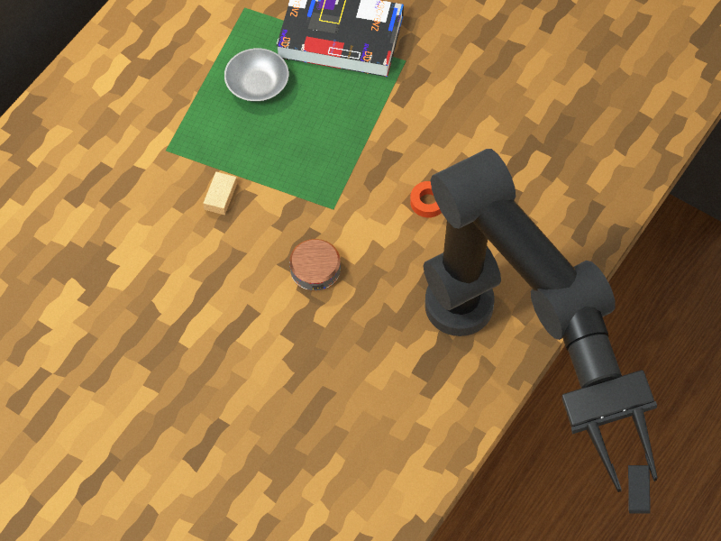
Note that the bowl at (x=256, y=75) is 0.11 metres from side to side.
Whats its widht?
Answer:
0.11 metres wide.
